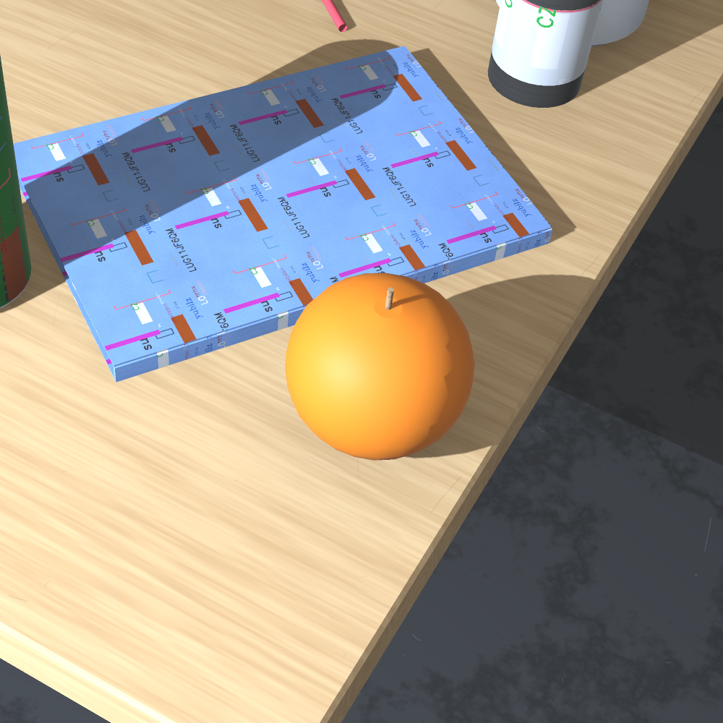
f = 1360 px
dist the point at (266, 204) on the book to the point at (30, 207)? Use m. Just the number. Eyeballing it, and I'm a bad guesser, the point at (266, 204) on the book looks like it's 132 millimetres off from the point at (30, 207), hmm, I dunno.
0.113

